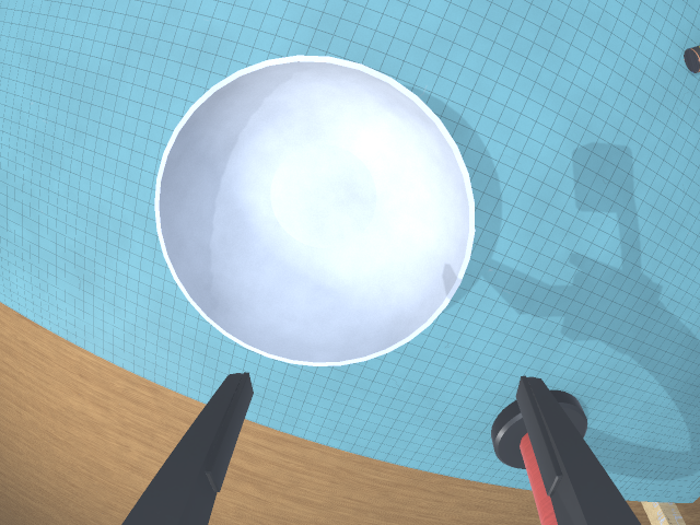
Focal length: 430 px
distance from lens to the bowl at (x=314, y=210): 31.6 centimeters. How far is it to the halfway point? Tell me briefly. Going by the figure you gave, it's 15.8 centimeters.
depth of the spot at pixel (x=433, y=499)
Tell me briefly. Seen from the camera, the spot at pixel (x=433, y=499) lies at a depth of 160.3 centimeters.
